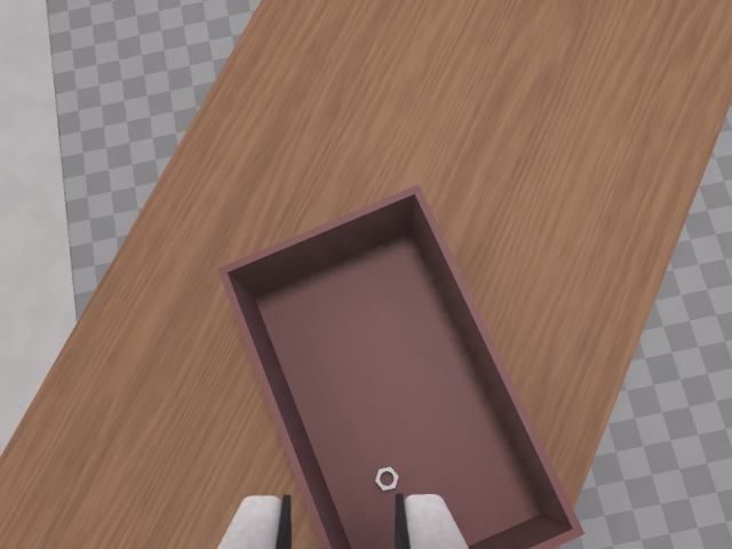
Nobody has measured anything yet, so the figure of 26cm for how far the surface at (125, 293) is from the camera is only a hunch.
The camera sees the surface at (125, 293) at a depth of 34cm.
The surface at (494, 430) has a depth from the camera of 31cm.
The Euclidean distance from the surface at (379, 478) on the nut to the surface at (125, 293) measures 16cm.
